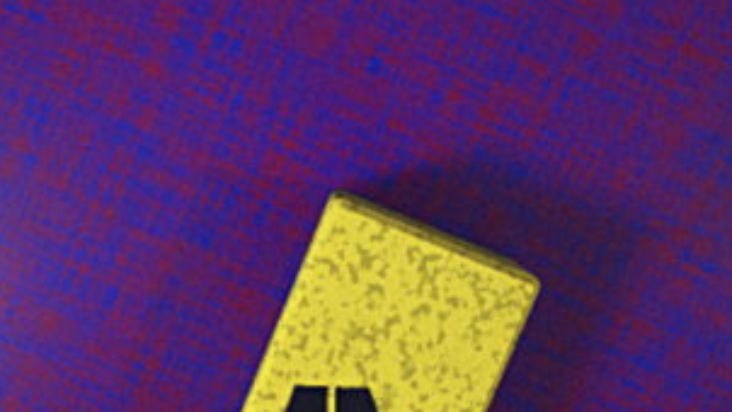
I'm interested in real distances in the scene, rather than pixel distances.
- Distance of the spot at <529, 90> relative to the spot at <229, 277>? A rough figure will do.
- Looks like 10 cm.
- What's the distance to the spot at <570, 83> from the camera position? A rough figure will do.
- Estimated at 21 cm.
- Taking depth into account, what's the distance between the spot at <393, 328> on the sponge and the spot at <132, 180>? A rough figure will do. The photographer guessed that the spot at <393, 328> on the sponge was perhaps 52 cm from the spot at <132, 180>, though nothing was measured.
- It's about 9 cm.
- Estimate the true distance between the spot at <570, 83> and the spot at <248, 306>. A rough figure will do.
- They're about 11 cm apart.
